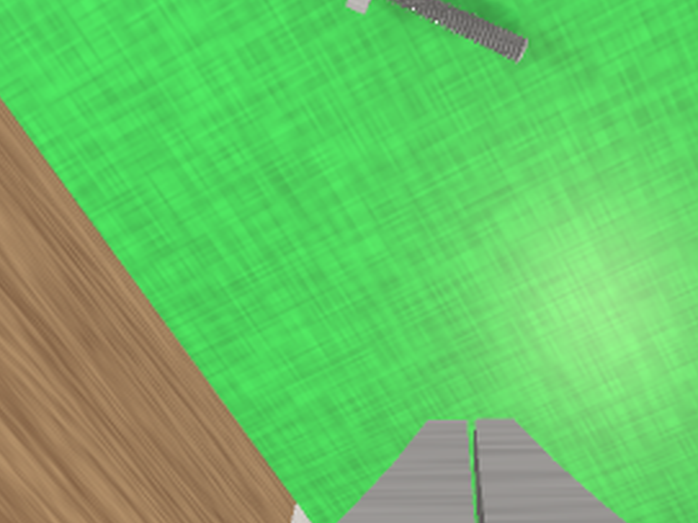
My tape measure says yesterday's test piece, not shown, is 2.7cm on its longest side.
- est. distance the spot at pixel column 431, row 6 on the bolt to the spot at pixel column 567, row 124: 8.8cm.
